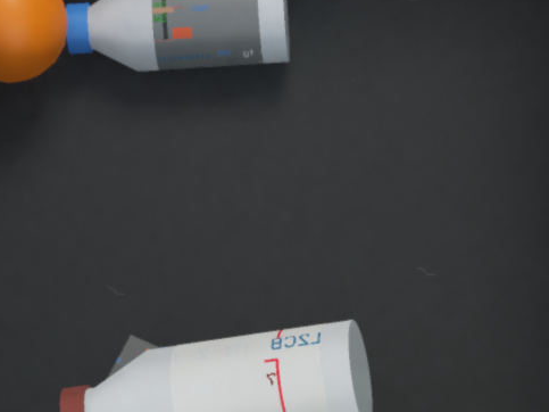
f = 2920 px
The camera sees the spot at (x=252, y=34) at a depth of 1.74 meters.
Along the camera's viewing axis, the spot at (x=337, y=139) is 1.76 meters out.
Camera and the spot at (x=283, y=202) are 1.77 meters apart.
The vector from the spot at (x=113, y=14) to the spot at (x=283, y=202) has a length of 0.15 meters.
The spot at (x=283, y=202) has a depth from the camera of 1.77 meters.
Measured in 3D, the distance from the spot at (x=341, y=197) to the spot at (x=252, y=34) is 0.11 meters.
